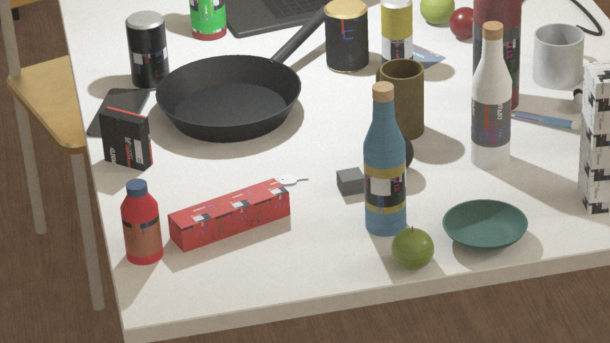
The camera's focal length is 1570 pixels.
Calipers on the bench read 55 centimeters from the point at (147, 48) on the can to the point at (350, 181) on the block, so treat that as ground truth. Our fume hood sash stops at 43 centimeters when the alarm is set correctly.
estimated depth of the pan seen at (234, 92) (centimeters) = 302
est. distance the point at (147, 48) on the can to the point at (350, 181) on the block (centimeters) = 55
